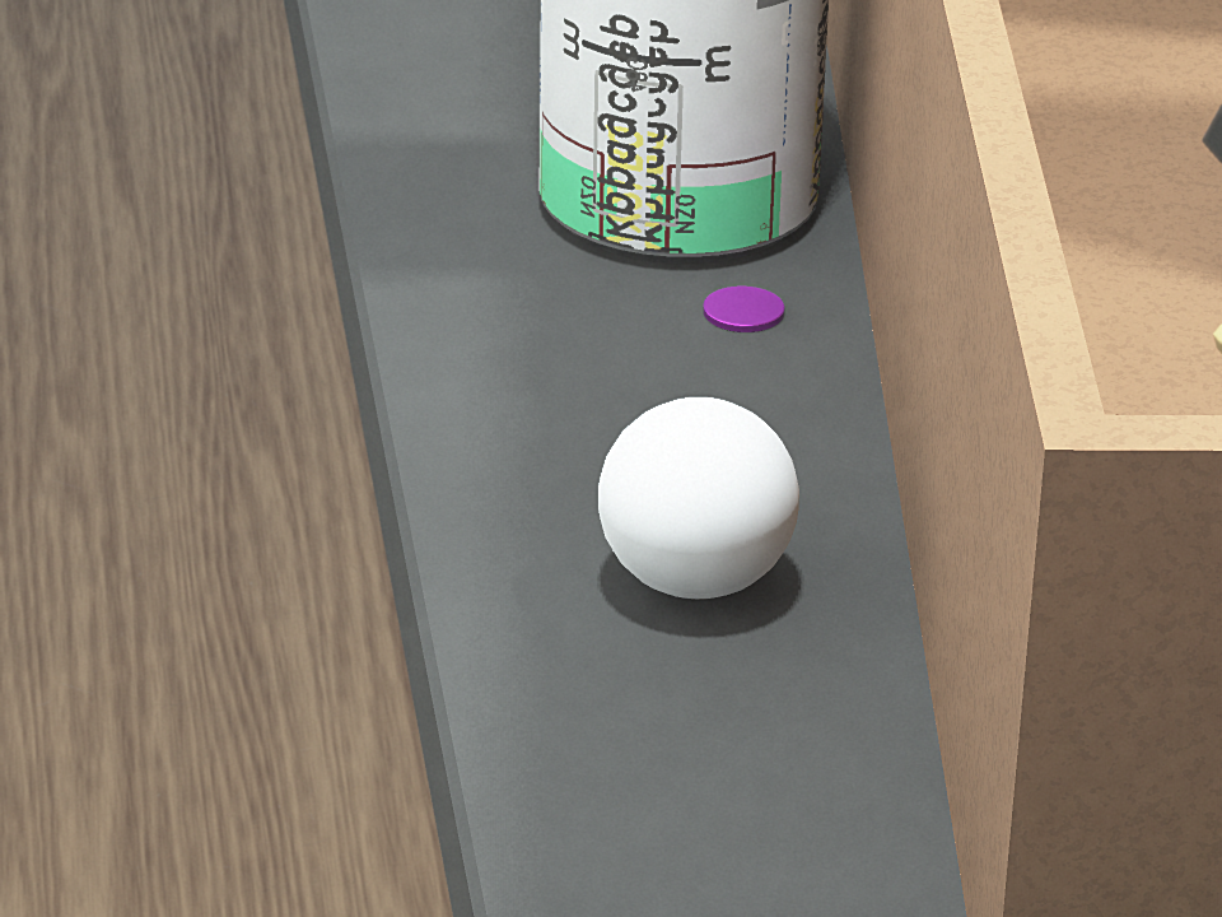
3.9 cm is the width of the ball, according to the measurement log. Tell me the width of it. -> For the ball, the width is 3.9 cm.
